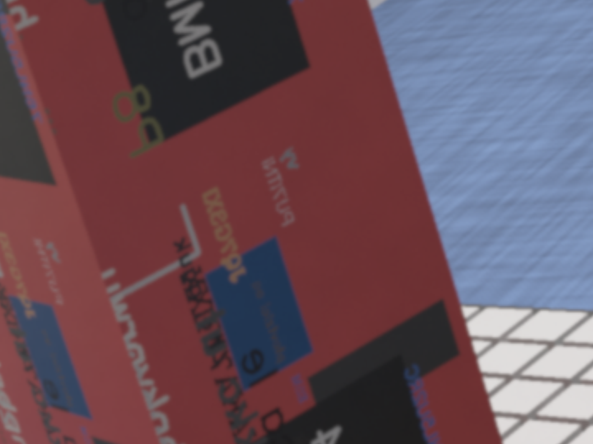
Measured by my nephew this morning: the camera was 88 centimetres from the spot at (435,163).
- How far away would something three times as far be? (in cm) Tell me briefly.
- That would be 264 centimetres.
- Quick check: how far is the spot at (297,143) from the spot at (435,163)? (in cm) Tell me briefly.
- Straight line: 52.8 centimetres.
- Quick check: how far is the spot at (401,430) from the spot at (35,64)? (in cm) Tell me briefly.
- It comes to 8.4 centimetres.
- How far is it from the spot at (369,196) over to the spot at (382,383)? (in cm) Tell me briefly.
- It comes to 2.8 centimetres.
